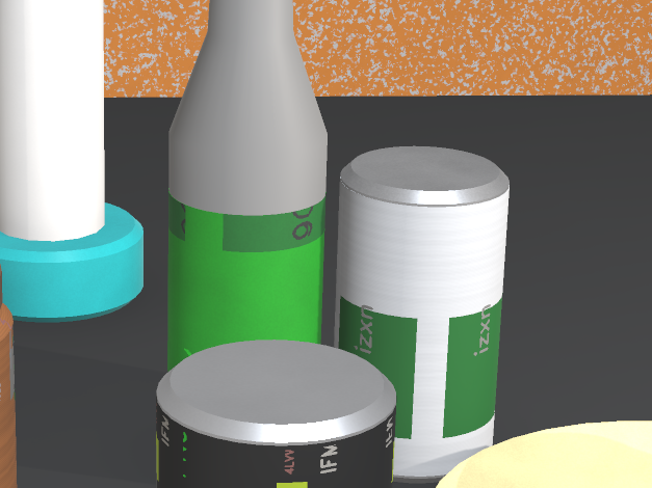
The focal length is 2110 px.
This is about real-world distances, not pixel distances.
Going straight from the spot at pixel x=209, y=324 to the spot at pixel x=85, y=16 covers 218 millimeters.
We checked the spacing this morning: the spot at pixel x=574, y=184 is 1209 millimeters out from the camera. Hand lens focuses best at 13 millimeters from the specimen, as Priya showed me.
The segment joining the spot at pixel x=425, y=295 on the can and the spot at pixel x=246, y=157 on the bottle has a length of 89 millimeters.
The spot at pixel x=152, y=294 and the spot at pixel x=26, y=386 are 124 millimeters apart.
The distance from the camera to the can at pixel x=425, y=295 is 803 millimeters.
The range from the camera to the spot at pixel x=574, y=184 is 1209 millimeters.
